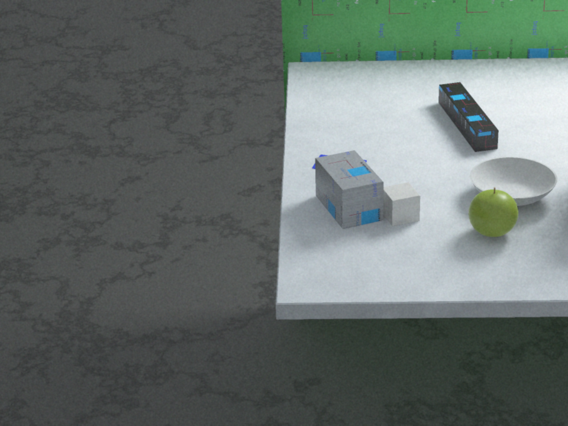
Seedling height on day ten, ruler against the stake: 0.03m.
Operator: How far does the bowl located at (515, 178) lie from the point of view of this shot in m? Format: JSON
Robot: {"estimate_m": 2.32}
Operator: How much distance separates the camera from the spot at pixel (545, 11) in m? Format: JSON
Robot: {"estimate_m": 2.72}
